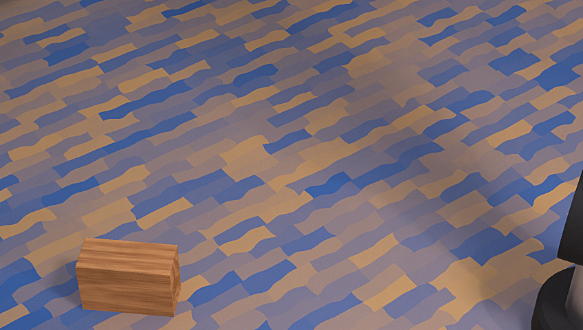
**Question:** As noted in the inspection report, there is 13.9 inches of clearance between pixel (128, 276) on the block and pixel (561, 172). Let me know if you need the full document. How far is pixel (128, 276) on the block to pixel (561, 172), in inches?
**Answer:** 13.9

